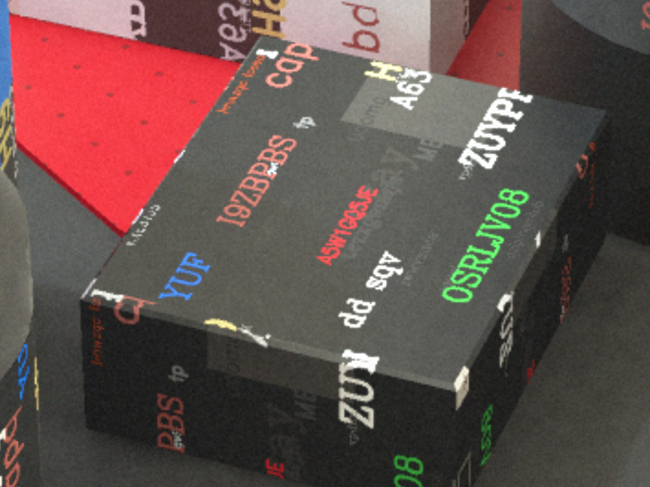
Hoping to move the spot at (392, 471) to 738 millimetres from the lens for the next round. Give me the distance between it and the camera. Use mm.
671
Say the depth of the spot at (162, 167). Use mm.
748
